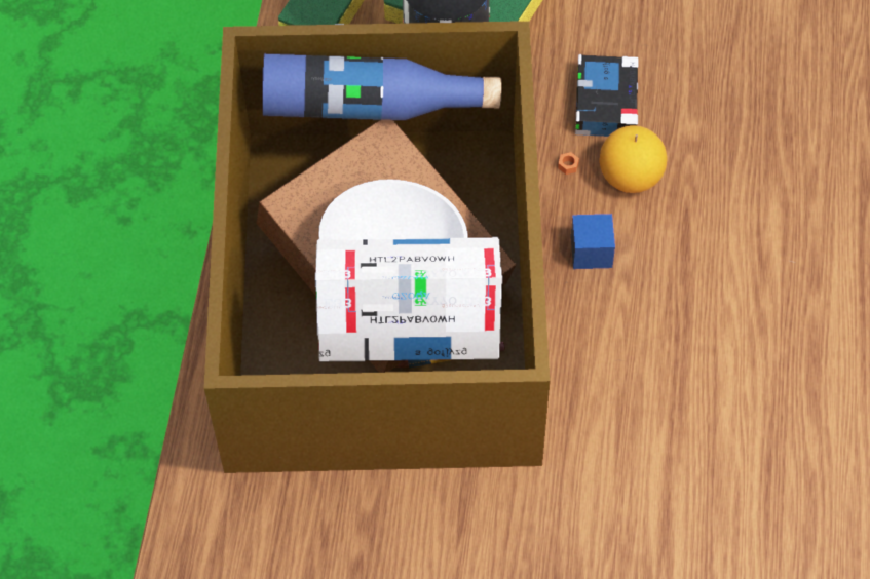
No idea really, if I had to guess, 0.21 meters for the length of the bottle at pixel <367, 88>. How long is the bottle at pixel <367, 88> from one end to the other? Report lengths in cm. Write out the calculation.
Distance from the camera ≈ 183.5 cm
Endpoints: (263, 84), (500, 92)
Apparent size = sqrt((500 - 263)^2 + (92 - 84)^2) = 237 px
Focal length ≈ 1890 px
True size = distance from the camera * apparent size / focal length = 183.5 * 237 / 1890 = 23.0 cm
